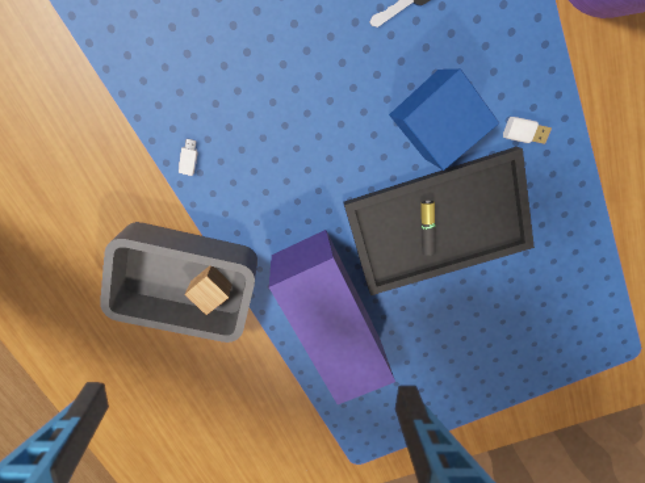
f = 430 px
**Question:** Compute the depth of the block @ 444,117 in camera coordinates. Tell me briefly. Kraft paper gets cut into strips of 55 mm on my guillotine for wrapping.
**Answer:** I'd say 290 mm.

